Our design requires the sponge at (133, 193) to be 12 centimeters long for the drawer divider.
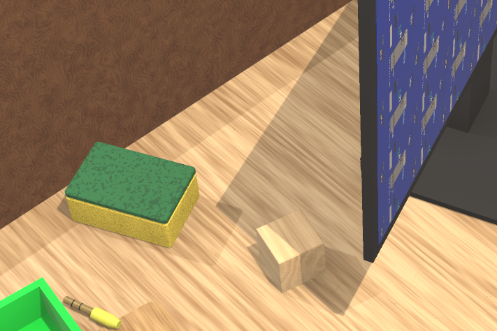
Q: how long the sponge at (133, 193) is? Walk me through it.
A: Distance ≈ 119.2 cm
Opposite edges: (74, 176), (191, 210)
Apparent size = √((191 − 74)² + (210 − 176)²) = 122 px
Focal length ≈ 1380 px
Actual size = distance × apparent size / focal length = 119.2 × 122 / 1380 = 10.5 cm
